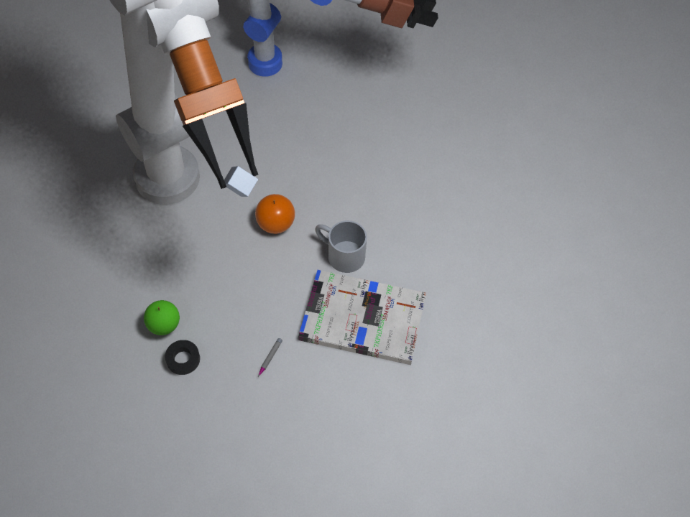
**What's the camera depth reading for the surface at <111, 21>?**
2.14 m

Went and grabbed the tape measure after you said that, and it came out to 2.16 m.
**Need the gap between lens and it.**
2.16 m

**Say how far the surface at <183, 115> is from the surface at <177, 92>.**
0.64 m

